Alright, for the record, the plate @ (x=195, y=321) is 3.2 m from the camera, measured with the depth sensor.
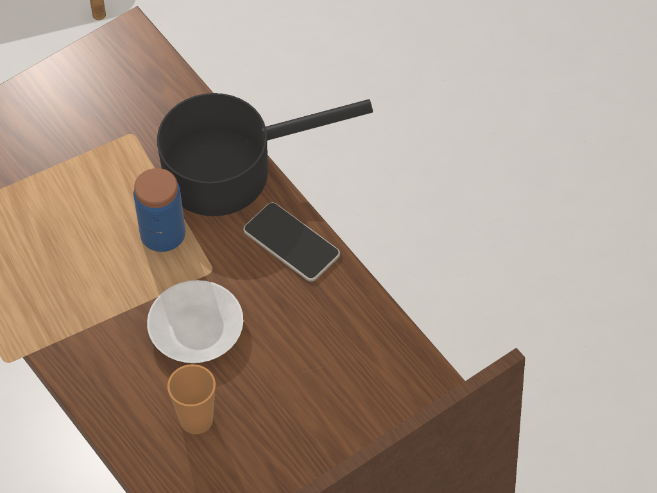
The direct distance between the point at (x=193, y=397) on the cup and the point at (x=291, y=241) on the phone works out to 0.3 m.
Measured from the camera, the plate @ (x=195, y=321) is 3.2 m away.
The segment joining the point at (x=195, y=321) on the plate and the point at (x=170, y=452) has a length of 0.2 m.
